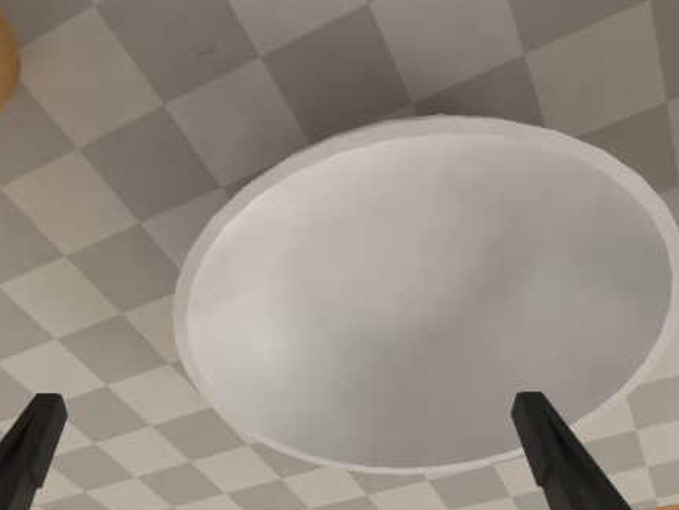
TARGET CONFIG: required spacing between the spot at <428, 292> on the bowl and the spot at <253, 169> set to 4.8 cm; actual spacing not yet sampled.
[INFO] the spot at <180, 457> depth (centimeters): 21.4
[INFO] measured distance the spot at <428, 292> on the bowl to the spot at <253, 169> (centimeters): 5.5
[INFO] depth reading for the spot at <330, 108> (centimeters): 13.1
